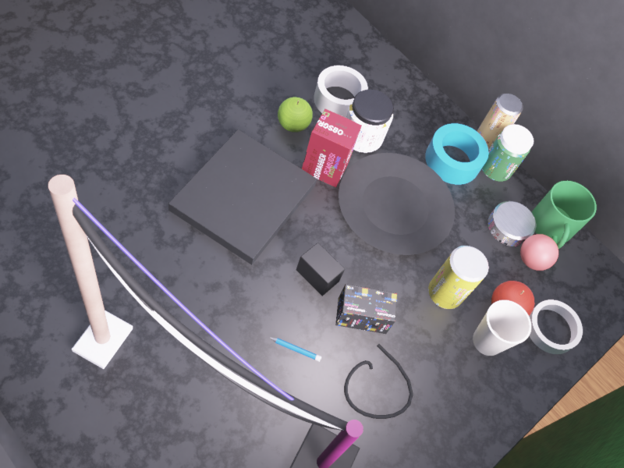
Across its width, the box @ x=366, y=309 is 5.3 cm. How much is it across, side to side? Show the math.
Physical size ≈ 5.3 cm (given)
No estimate is needed, so the answer is 5.3 cm.
